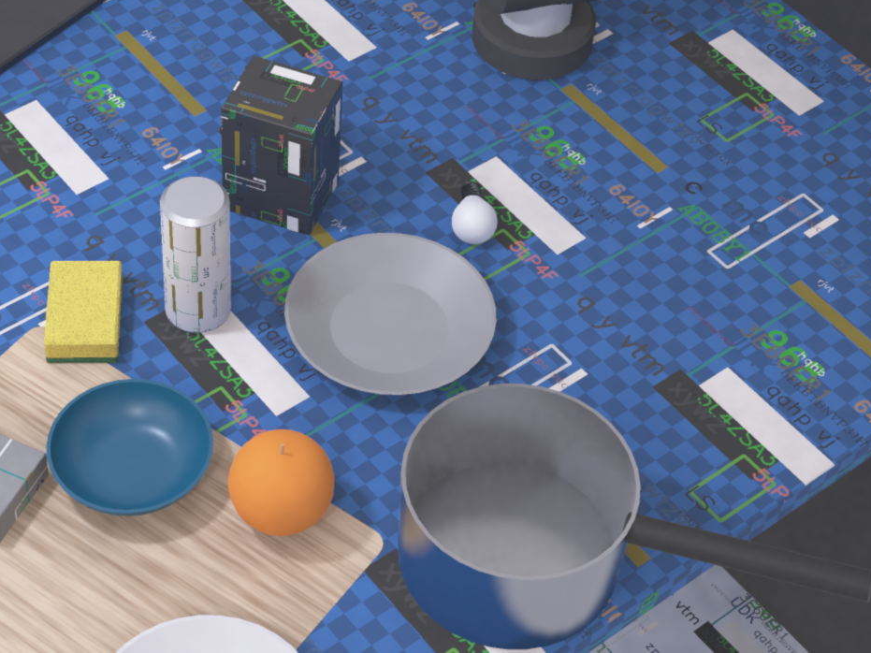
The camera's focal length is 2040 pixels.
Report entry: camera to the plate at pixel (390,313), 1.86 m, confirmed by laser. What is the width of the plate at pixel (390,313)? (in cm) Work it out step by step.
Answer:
Distance from the camera = 186.0 cm (from the question)
Edge pixels: (284, 313), (495, 313)
Size in the image = 495 - 284 = 211 px
True size = distance from the camera × size in the image / focal length = 186.0 × 211 / 2040 = 19.2 cm
